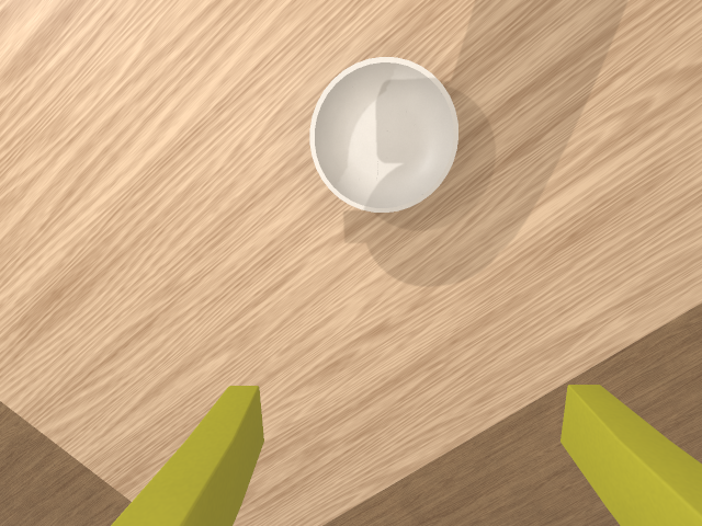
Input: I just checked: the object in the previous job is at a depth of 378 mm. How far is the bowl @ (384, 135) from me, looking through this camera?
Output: 262 mm.
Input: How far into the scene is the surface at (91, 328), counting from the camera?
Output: 318 mm.
